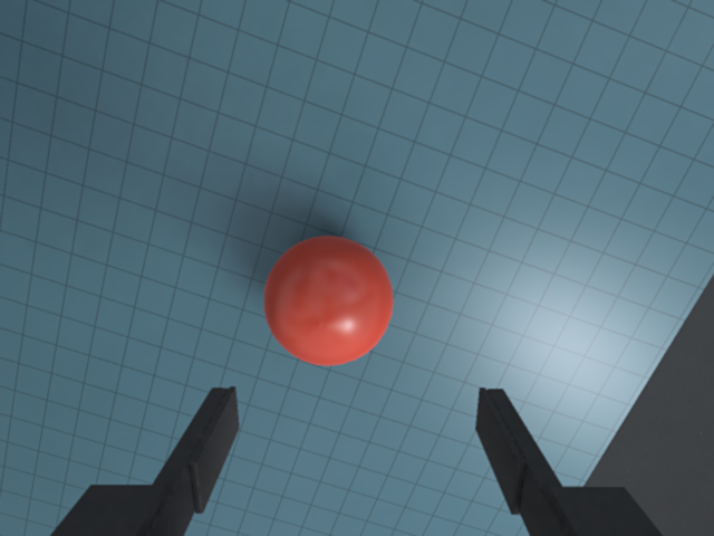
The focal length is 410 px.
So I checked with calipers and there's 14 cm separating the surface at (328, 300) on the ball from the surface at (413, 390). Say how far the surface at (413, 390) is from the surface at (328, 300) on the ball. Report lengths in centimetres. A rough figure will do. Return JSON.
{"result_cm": 14}
